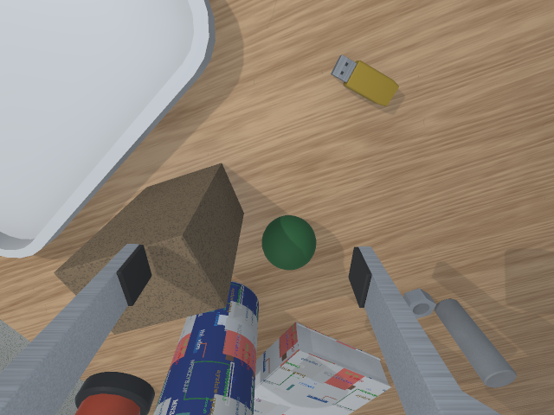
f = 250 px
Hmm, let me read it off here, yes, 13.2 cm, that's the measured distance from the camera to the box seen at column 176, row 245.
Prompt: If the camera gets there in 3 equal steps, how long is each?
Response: 4.4 cm

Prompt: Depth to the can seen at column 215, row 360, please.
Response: 21.7 cm

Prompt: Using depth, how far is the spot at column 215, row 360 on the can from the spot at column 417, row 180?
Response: 25.3 cm

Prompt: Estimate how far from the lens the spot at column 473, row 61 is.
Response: 20.1 cm

